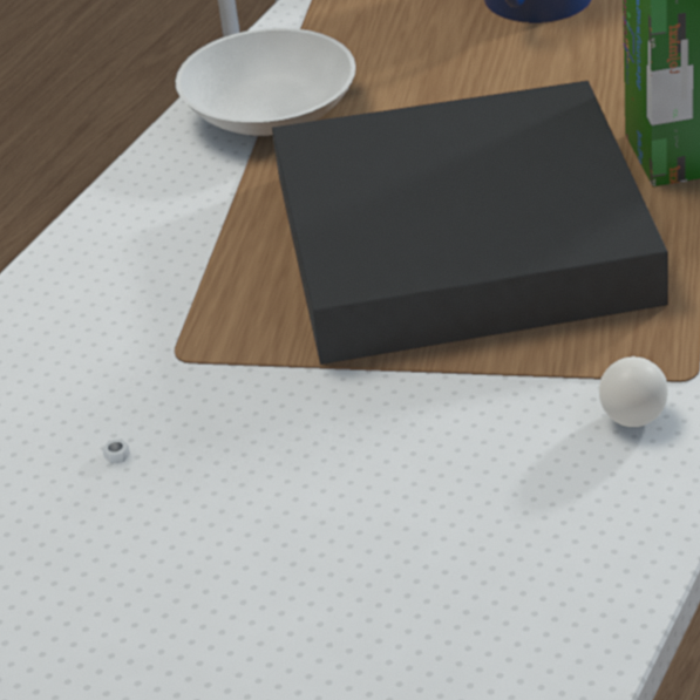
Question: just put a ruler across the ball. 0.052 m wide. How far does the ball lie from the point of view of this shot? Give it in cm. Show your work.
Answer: Physical size ~ 5.2 cm (your figure)
Opposite edges: (599, 392), (667, 392)
Size in pixels = 667 - 599 = 68 px
Focal length ~ 2060 px
Depth = focal length * physical size / size in pixels = 2060 * 5.2 / 68 = 157.5 cm
